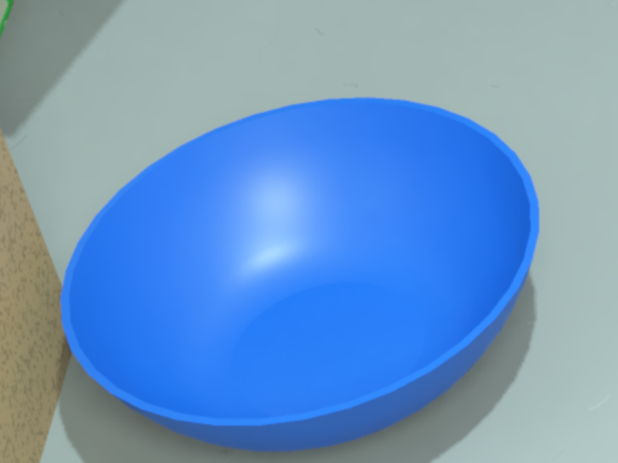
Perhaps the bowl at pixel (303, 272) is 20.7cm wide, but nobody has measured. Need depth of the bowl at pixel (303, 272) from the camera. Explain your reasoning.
Physical size ≈ 16.5 cm
Endpoints: (74, 353), (536, 199)
Size in the image = sqrt((536 - 74)^2 + (353 - 199)^2) = 487 px
Focal length ≈ 2520 px
Depth = focal length * physical size / size in the image = 2520 * 16.5 / 487 = 85.4 cm
